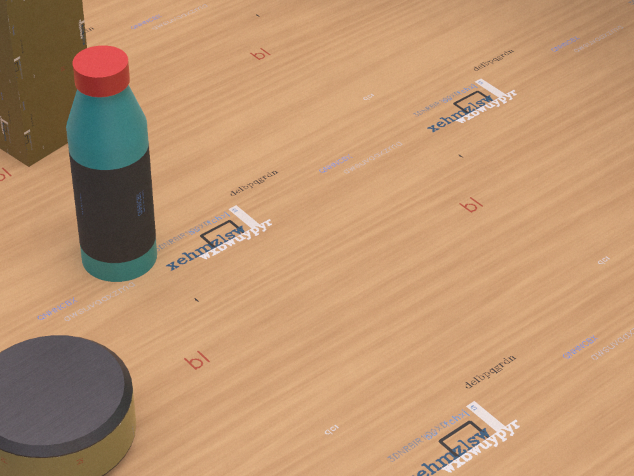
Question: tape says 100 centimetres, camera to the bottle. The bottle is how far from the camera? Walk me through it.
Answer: Distance from the camera = 100.0 cm (given)
Answer: 100.0 cm
